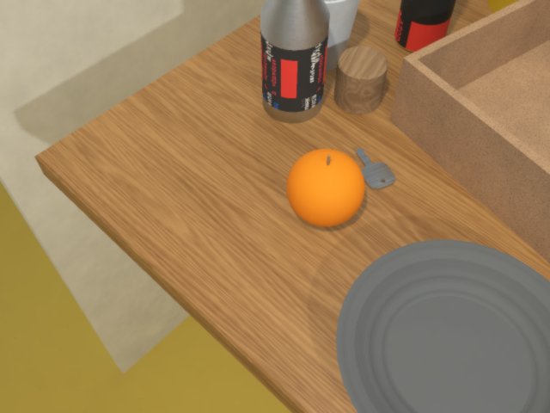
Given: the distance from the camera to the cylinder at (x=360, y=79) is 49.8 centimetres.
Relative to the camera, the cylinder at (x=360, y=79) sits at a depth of 49.8 centimetres.
